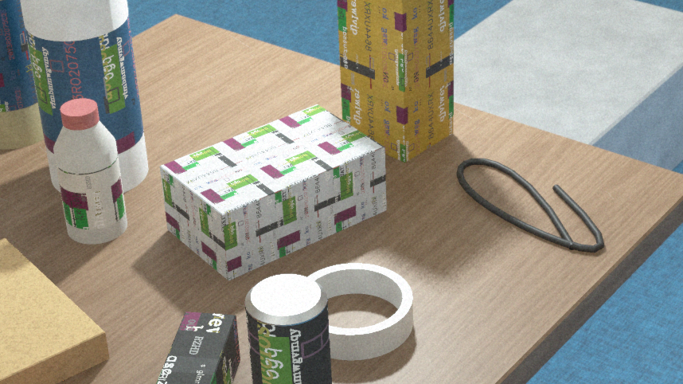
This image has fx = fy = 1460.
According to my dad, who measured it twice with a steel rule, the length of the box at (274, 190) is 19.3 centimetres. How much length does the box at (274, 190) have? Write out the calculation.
Physical span = 19.3 cm (given)
No estimate is needed, so the answer is 19.3 cm.
